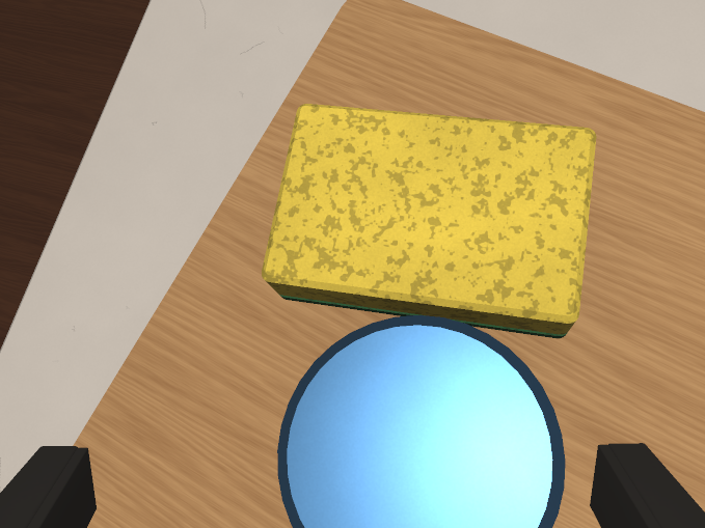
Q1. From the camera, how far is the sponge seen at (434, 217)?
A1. 230 millimeters.

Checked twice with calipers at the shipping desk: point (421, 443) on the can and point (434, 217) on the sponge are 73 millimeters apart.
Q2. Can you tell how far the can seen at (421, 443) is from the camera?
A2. 202 millimeters.

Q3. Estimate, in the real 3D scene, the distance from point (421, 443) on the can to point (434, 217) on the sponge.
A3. 73 millimeters.

